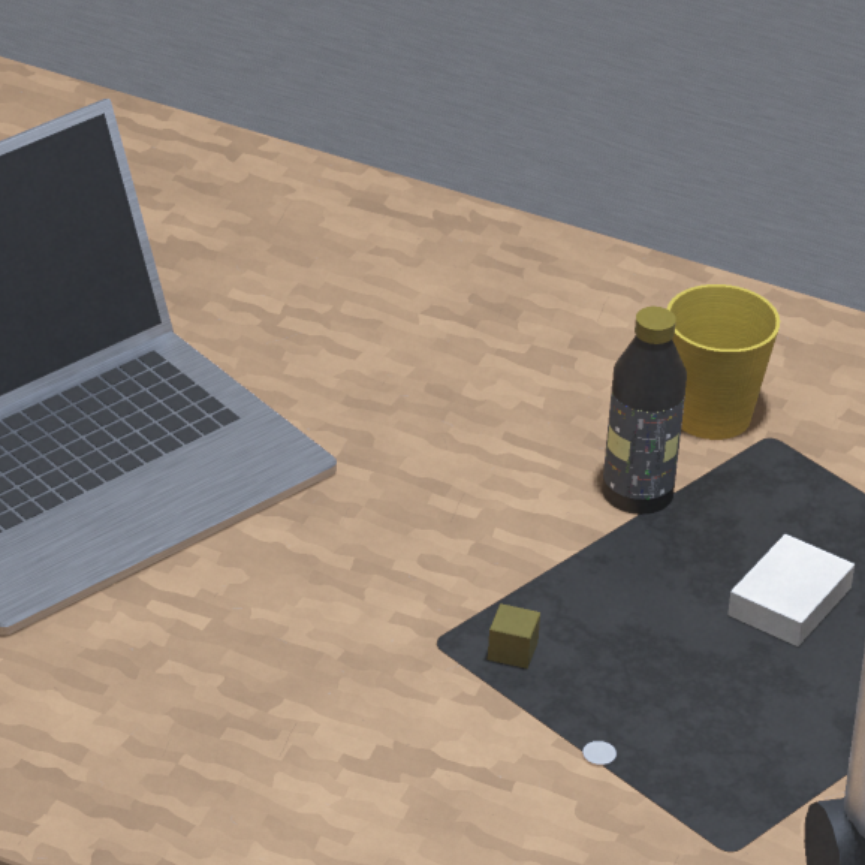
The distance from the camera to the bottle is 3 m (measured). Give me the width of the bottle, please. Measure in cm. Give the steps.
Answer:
Distance = 300.0 cm (as stated)
Opposite edges: (609, 406), (681, 414)
Span in the image = sqrt((681 - 609)^2 + (414 - 406)^2) = 72 px
Focal length: about 3680 px
True span = distance * span in the image / focal length = 300.0 * 72 / 3680 = 5.9 cm
